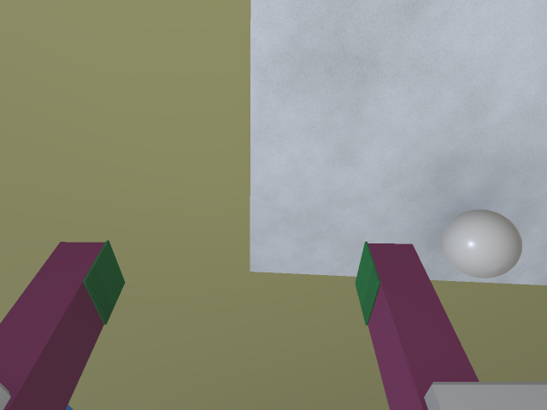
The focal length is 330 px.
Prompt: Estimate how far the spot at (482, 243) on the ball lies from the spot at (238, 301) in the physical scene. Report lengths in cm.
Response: 17.6 centimetres

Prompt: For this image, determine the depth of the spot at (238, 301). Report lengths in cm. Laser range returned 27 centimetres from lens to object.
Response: 27 centimetres

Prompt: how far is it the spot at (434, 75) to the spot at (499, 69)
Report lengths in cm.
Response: 2.9 centimetres

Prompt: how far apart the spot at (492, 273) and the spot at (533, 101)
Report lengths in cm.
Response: 9.1 centimetres

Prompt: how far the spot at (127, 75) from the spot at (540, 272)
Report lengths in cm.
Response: 29.5 centimetres

